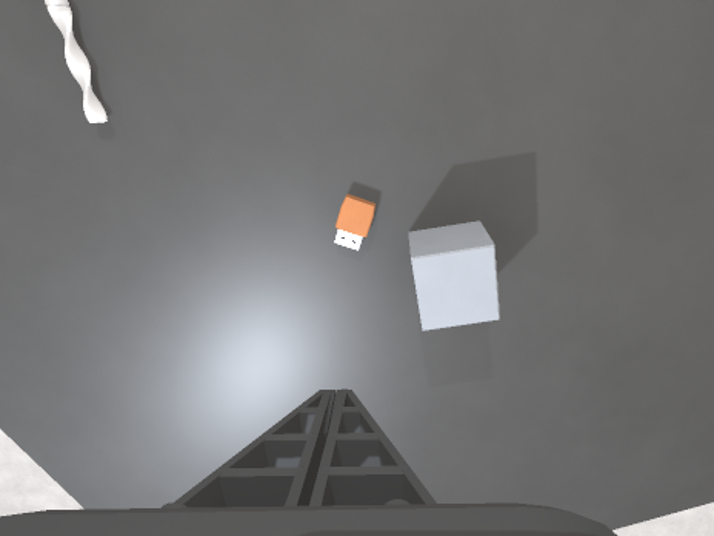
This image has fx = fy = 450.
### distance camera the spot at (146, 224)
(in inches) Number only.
10.5

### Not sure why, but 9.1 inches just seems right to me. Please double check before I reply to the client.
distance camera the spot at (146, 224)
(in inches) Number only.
10.5

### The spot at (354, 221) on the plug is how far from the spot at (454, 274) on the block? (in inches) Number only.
2.5

